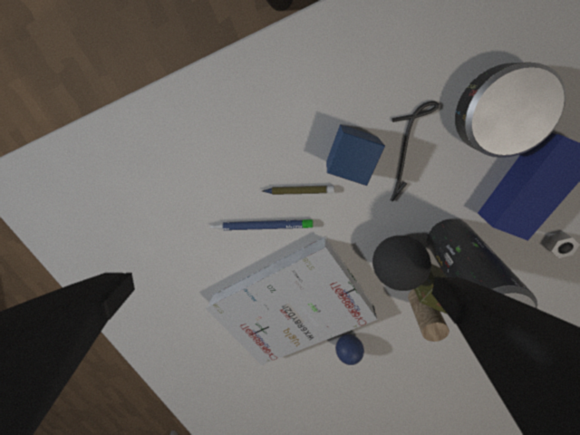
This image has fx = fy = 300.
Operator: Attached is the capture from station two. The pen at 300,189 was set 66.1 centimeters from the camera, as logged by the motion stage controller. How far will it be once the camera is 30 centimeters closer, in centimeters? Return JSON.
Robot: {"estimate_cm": 36.1}
